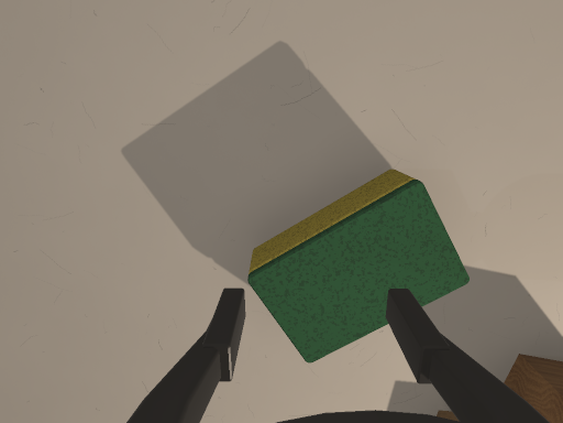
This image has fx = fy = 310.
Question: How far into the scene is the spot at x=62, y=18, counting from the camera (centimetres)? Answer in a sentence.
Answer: The z-distance from the camera to the spot at x=62, y=18 is 17 cm.

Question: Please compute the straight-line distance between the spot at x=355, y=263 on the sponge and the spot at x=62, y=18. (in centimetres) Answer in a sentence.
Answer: A string stretched from the spot at x=355, y=263 on the sponge to the spot at x=62, y=18 would measure 20.7 cm.

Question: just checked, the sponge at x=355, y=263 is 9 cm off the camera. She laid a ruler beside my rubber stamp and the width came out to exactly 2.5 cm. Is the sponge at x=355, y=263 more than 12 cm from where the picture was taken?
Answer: no

